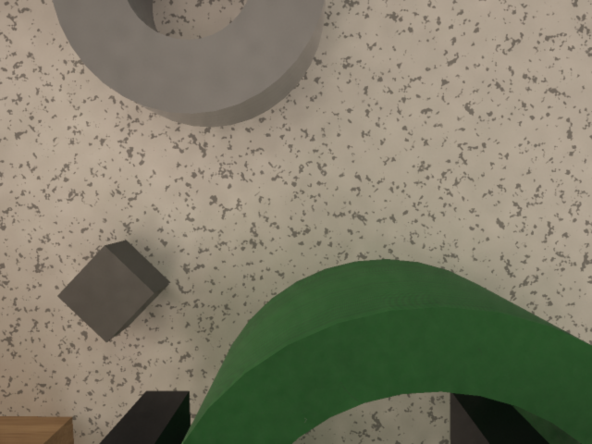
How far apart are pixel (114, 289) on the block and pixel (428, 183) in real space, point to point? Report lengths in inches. 4 inches
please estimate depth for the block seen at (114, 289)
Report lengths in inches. 4 inches
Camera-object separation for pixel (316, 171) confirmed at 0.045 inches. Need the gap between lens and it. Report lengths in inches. I think there's been a mix-up: it looks like 4 inches, not 0.045 inches.
